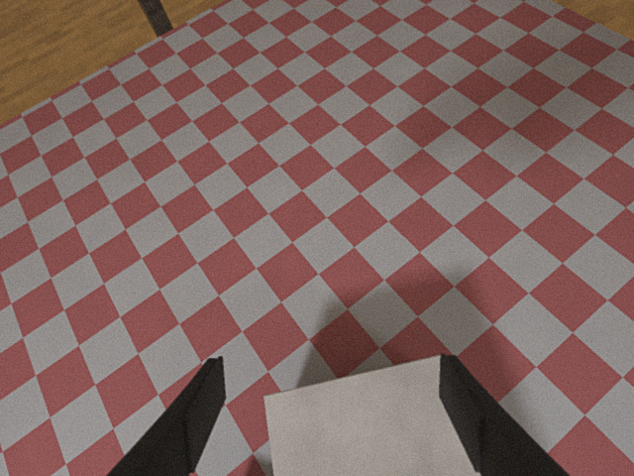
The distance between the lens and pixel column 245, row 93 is 479 mm.
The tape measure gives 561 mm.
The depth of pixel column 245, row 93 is 561 mm.
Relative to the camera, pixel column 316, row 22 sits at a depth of 615 mm.
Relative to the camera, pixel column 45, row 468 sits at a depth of 365 mm.
